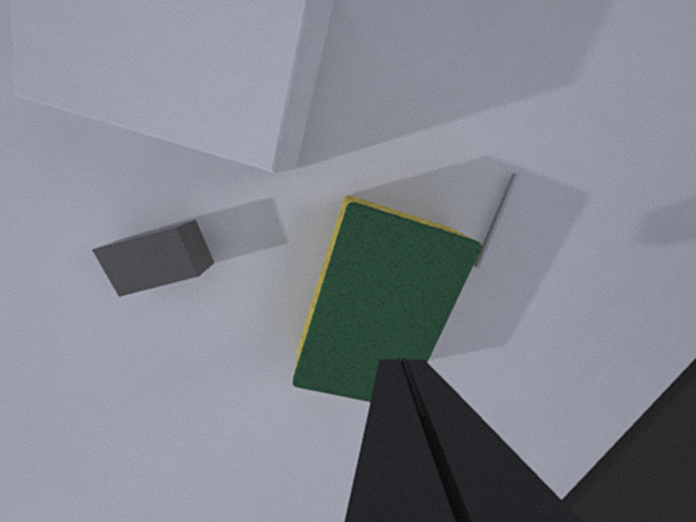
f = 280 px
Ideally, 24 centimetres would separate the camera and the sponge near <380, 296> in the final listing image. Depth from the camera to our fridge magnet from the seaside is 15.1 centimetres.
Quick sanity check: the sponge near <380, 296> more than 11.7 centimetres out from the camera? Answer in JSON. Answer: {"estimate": true}
